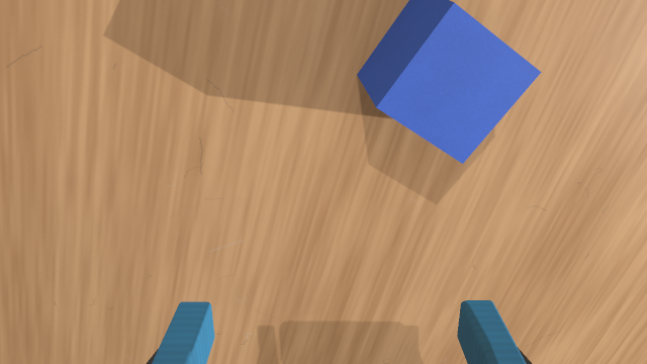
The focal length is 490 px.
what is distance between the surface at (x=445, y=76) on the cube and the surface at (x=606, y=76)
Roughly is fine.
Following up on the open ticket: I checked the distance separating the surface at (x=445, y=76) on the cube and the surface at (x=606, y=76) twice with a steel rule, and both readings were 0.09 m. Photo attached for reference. 0.09 m.
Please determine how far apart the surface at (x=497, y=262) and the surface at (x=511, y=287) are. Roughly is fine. 0.02 m.
